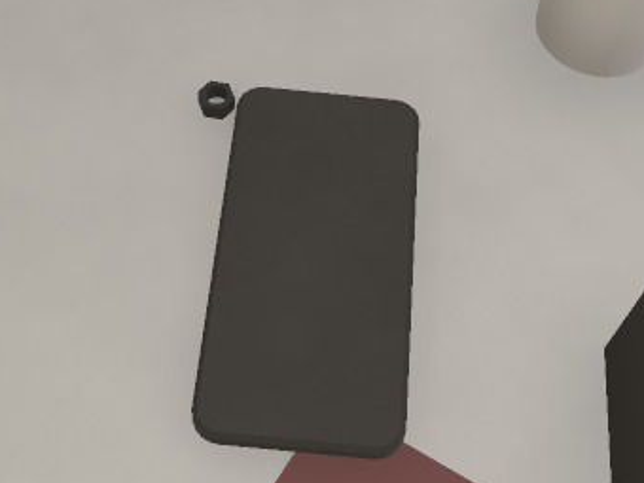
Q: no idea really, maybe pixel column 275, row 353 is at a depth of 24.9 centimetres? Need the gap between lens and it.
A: Pixel column 275, row 353 has a depth from the camera of 34 centimetres.
